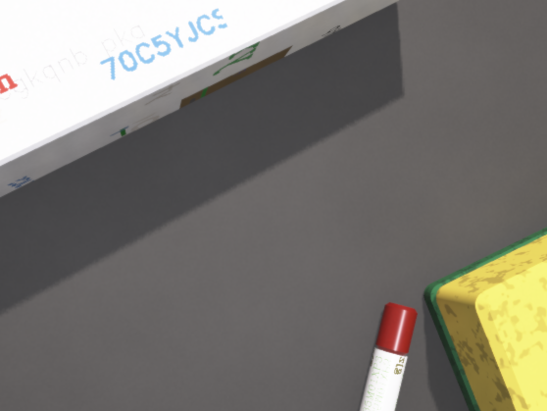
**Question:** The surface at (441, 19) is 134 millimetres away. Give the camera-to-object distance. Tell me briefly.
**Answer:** The depth is 134 millimetres.

